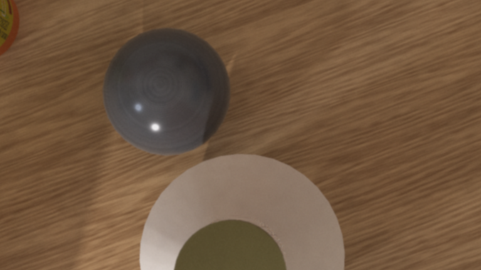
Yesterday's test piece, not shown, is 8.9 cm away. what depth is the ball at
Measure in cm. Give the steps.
Actual size ≈ 6.5 cm
Opposite edges: (113, 56), (219, 126)
Apparent size = sqrt((219 - 113)^2 + (126 - 56)^2) = 127 px
Focal length ≈ 1060 px
Distance = focal length * actual size / apparent size = 1060 * 6.5 / 127 = 54.3 cm
